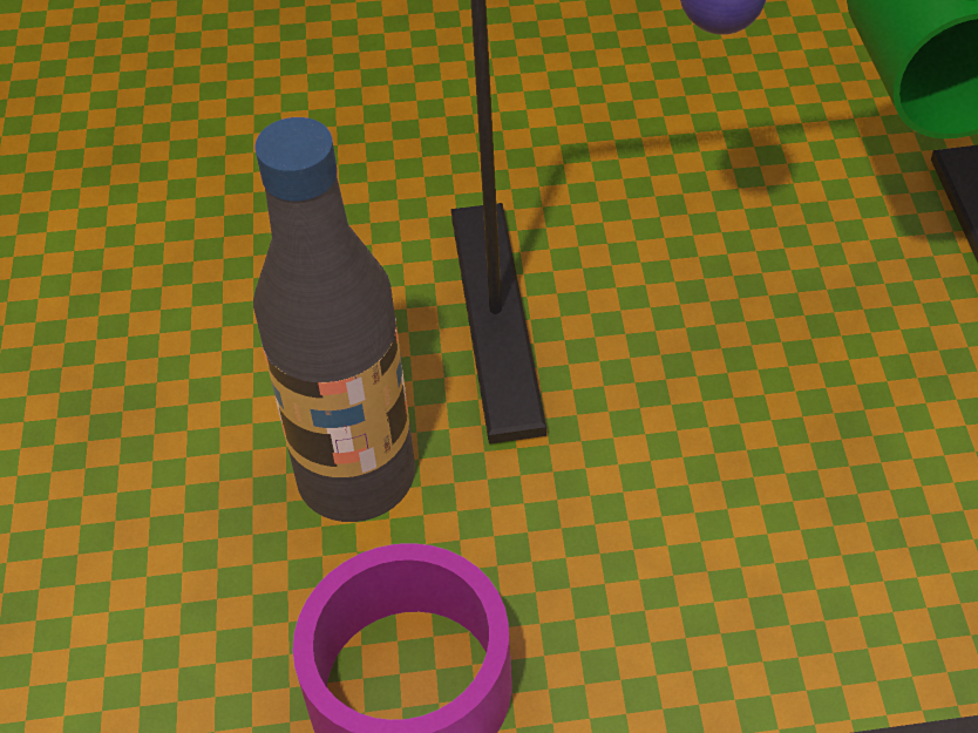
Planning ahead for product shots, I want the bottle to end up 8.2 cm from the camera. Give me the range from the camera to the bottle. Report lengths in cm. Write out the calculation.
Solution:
Actual span ~ 5.7 cm
Edges: (261, 334), (392, 303)
Span in pixels = sqrt((392 - 261)**2 + (334 - 303)**2) = 135 px
Focal length ~ 1530 px
Distance from the camera = focal length * actual span / span in pixels = 1530 * 5.7 / 135 = 64.6 cm
